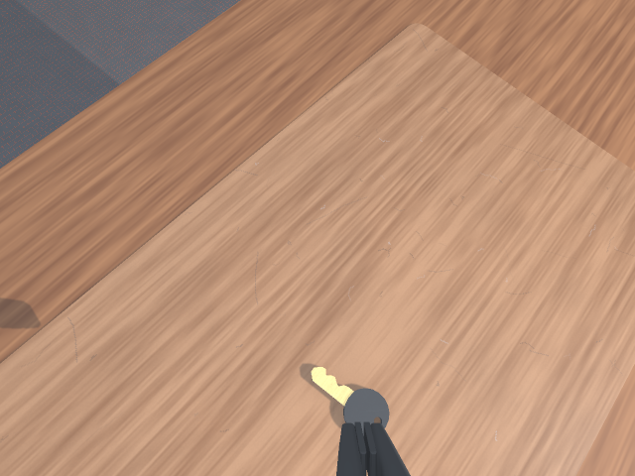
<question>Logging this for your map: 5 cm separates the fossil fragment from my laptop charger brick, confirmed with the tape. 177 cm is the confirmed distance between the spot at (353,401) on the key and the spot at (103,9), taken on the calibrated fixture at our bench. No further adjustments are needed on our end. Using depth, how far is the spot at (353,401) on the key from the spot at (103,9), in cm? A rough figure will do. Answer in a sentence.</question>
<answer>I get 177 cm.</answer>
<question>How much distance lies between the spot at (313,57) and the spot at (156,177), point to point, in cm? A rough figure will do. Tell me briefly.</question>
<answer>13 cm</answer>
